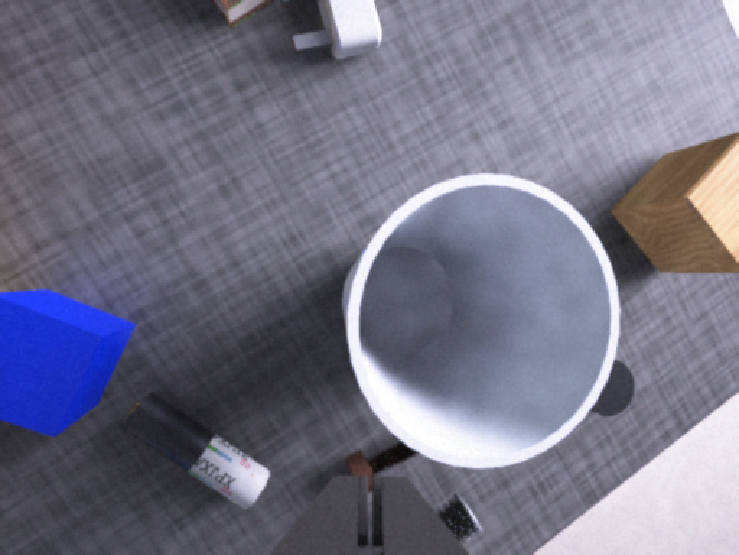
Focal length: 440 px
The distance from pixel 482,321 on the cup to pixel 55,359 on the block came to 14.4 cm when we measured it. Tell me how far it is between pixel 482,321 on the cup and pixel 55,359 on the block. 14.4 cm
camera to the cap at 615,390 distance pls That's 19.9 cm.
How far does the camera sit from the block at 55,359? 13.6 cm.
